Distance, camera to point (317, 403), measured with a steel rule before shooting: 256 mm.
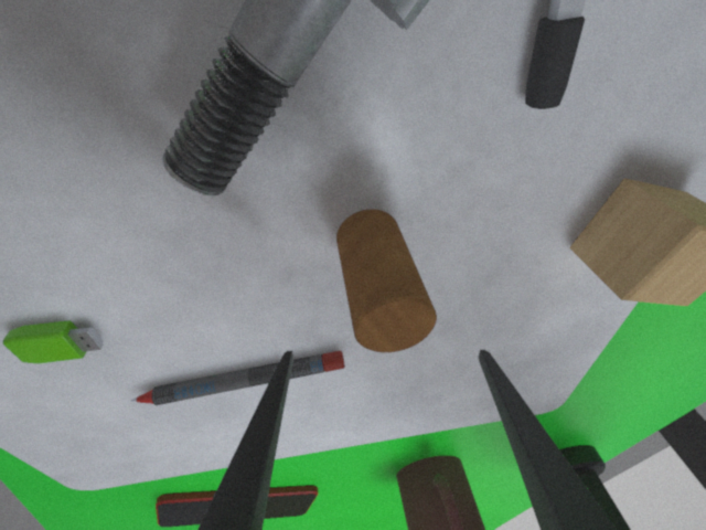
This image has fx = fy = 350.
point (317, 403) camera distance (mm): 256
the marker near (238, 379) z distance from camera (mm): 208
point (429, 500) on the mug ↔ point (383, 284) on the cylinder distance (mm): 315
